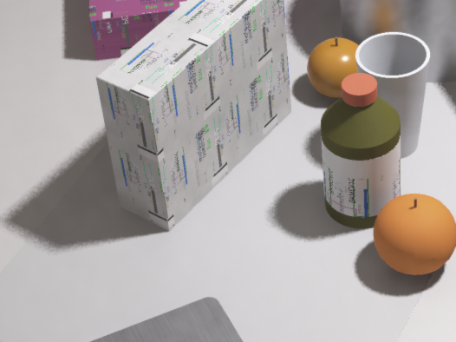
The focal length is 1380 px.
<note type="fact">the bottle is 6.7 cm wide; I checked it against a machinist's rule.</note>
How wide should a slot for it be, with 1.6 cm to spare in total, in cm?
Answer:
8.3 cm
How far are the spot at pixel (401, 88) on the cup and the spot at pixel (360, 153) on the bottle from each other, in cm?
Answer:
9.1 cm
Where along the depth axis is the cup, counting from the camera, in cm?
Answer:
123.3 cm
